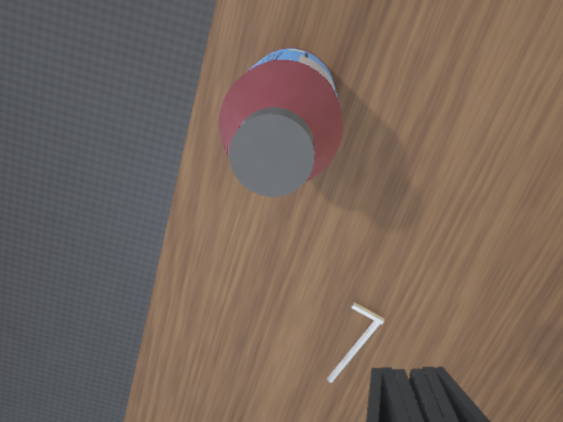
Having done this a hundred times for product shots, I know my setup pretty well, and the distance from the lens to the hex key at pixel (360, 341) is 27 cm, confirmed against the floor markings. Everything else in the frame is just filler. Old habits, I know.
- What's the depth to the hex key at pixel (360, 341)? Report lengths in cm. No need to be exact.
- 27 cm
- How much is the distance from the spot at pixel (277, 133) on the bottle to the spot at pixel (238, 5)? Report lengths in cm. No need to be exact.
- 12 cm
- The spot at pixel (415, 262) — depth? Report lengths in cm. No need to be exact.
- 25 cm
